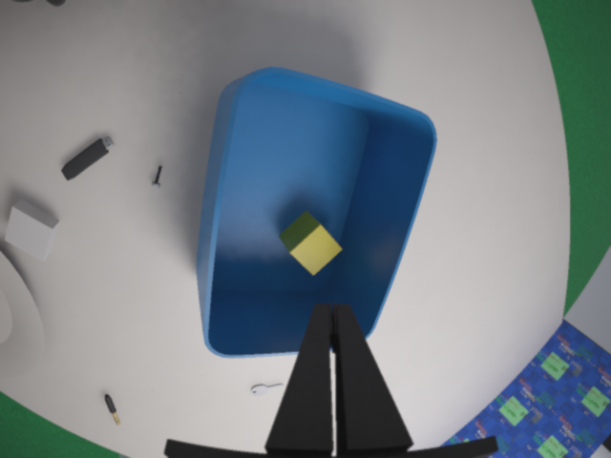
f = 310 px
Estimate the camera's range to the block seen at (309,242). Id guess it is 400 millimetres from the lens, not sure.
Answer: approximately 250 millimetres
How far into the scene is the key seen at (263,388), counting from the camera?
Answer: approximately 349 millimetres
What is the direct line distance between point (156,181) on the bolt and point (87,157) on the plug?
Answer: approximately 59 millimetres
